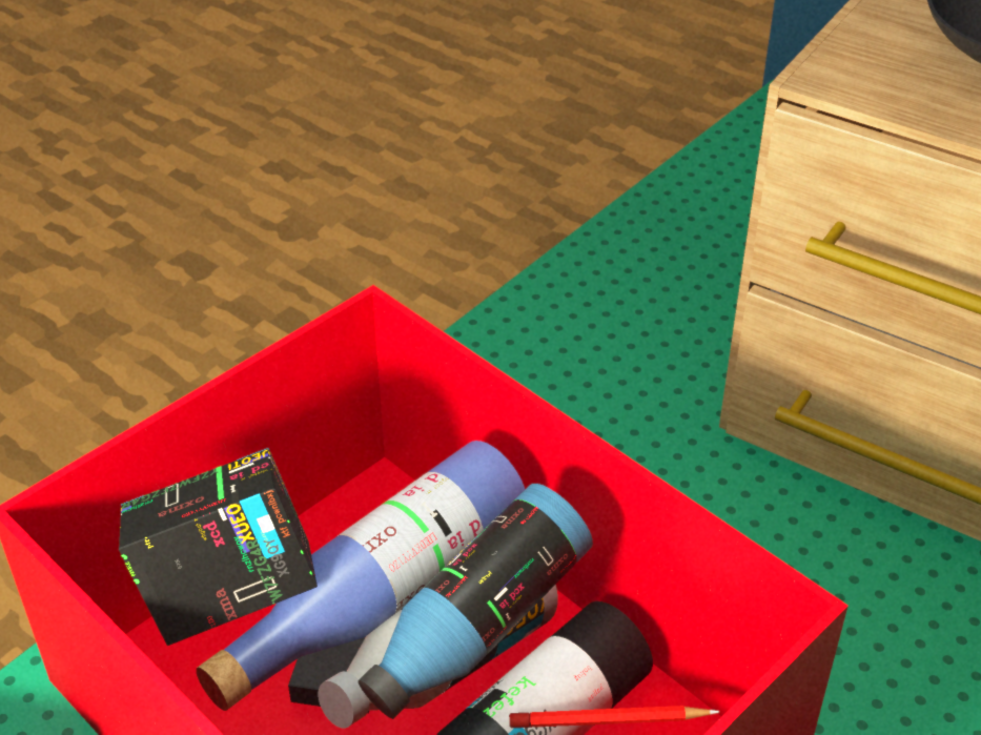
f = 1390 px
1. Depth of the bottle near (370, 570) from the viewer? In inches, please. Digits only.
33
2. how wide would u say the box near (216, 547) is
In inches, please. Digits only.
4
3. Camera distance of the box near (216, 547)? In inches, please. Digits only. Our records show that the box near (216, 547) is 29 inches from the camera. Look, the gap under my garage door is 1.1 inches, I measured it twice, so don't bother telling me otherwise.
29
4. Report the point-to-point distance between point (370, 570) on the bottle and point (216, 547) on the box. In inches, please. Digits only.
4
